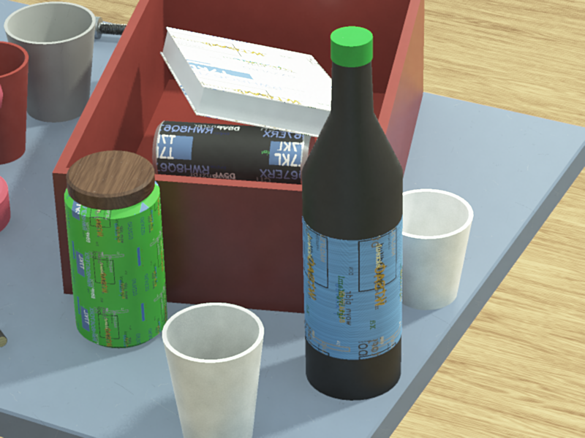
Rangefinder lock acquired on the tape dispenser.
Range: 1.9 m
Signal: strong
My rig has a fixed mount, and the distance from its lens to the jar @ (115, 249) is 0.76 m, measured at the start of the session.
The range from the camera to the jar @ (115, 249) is 0.76 m.
